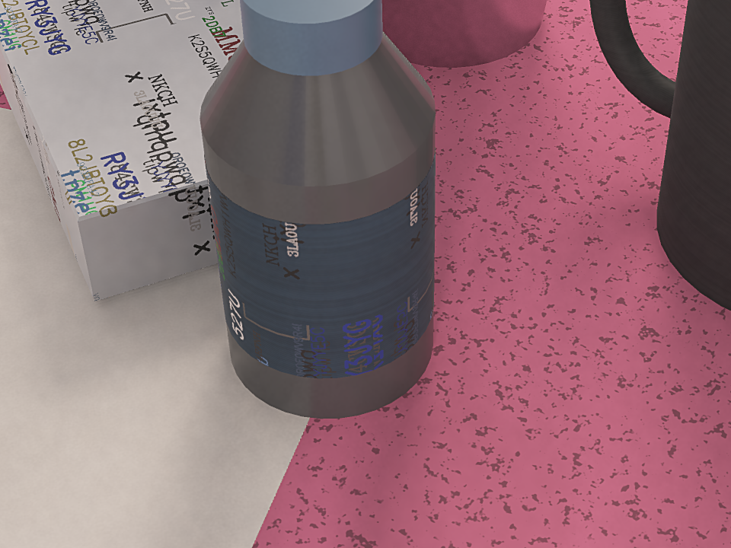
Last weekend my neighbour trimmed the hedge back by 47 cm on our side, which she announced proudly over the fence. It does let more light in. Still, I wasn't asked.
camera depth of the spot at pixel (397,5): 46 cm.
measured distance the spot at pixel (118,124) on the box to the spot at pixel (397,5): 10 cm.
